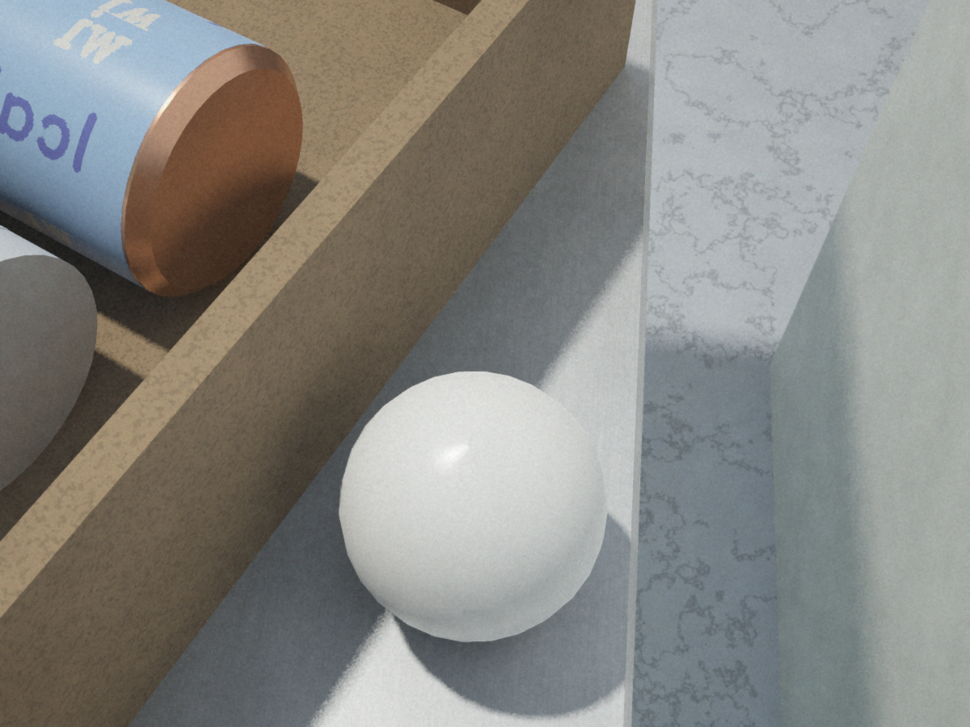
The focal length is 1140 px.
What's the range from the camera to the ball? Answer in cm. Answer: About 21.4 cm
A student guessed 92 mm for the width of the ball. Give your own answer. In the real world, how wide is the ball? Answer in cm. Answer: About 5.4 cm
